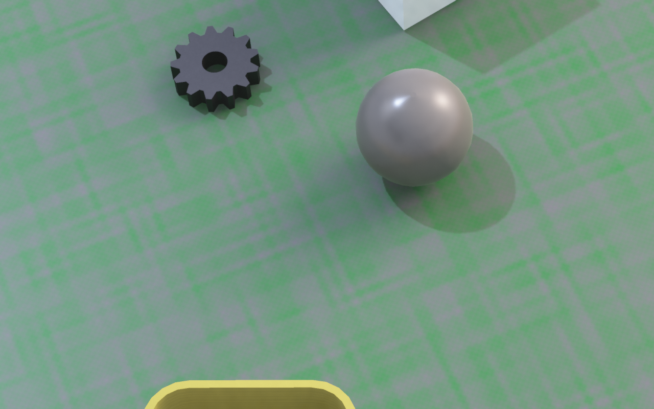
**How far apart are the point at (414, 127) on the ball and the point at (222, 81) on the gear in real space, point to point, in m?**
0.09 m.

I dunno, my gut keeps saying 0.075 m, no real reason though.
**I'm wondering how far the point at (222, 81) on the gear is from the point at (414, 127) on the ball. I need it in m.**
0.09 m.

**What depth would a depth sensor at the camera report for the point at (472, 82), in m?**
0.756 m.

